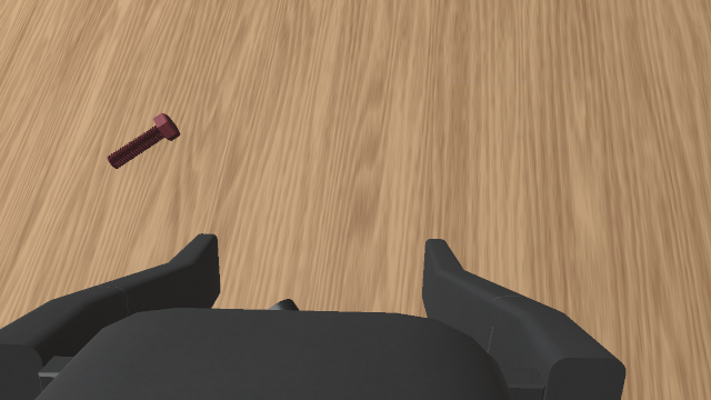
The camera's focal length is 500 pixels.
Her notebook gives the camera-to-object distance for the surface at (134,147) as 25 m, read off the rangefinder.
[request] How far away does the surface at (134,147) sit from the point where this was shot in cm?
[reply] It looks closer to 25 cm, so I'd double-check that 25 m.
